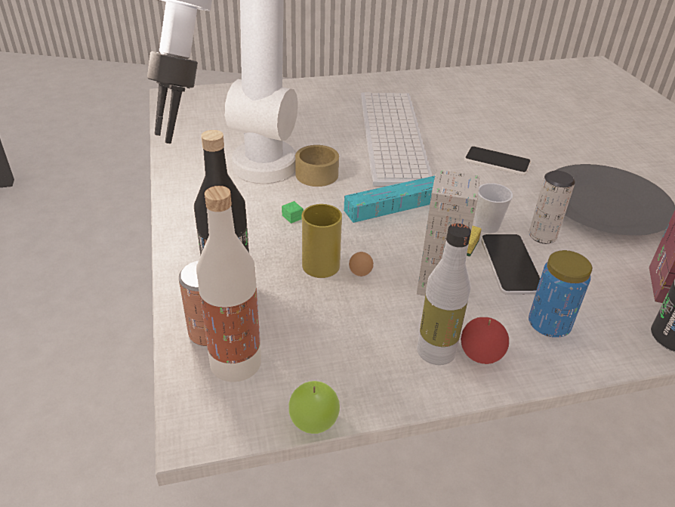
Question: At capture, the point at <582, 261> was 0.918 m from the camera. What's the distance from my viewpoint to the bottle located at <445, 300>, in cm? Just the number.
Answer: 84.2

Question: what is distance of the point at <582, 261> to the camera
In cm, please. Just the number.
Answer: 91.8

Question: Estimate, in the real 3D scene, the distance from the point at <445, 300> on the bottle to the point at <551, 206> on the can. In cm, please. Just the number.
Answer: 38.4

